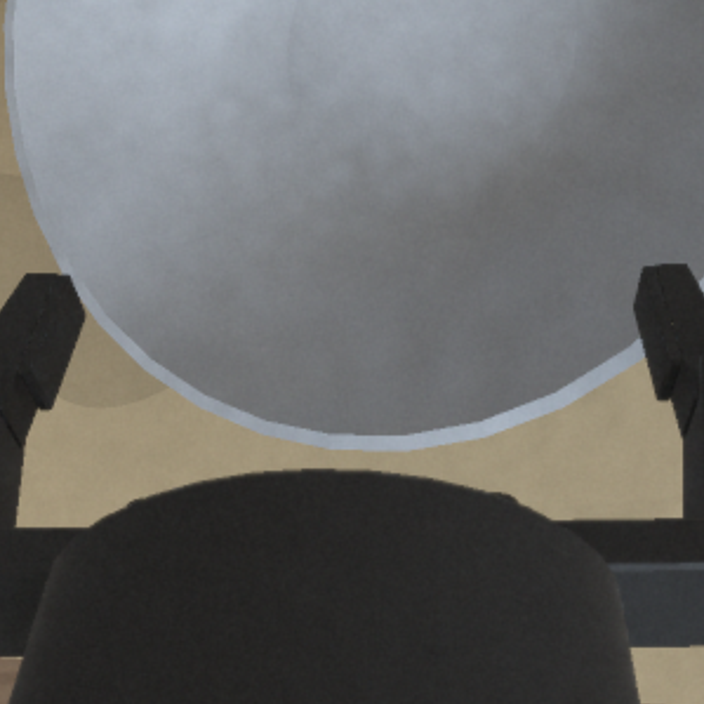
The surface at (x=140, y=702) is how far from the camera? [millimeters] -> Close to 70 mm.
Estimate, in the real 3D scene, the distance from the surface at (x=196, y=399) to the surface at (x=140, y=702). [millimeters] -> ~124 mm
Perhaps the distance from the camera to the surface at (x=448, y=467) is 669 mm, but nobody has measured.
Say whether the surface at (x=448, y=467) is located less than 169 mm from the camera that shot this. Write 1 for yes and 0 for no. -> 0
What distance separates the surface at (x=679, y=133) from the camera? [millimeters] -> Somewhere near 170 mm.
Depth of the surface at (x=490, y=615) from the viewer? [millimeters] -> Somewhere near 74 mm.
